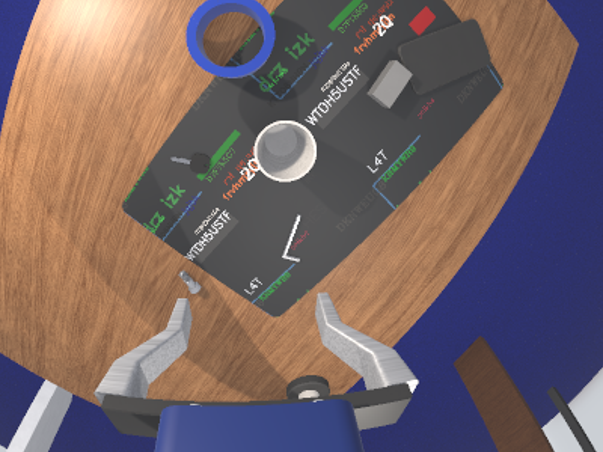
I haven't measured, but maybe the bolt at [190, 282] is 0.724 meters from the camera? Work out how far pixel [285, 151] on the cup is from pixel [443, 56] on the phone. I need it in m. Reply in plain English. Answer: ~0.261 meters
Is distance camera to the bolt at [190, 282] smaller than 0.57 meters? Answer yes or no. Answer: Yes.
